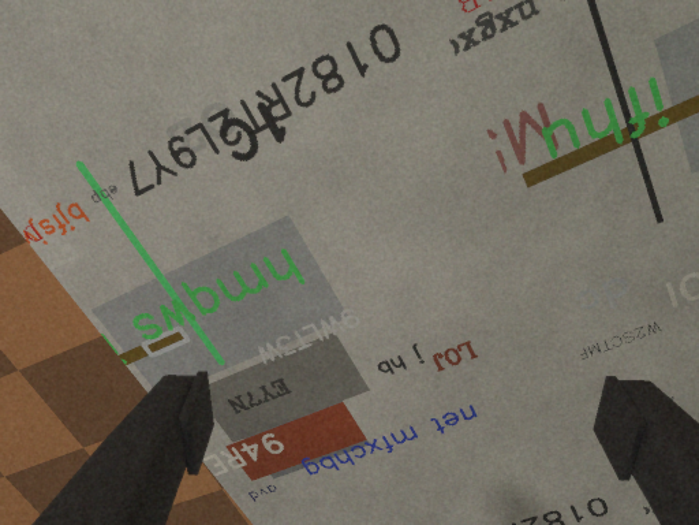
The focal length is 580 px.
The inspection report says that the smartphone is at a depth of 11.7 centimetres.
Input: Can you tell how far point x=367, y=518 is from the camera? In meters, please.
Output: 0.227 m
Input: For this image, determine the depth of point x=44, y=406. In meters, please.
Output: 0.211 m
